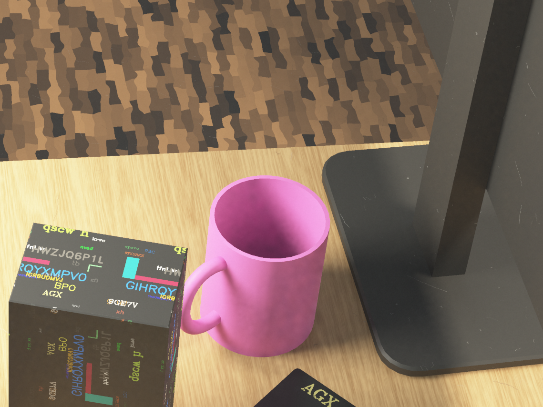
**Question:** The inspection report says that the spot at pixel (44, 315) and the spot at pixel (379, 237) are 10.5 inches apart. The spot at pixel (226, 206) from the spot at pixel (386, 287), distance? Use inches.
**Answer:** About 4.1 inches.

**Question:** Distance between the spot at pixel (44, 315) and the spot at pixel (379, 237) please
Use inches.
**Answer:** 10.5 inches.

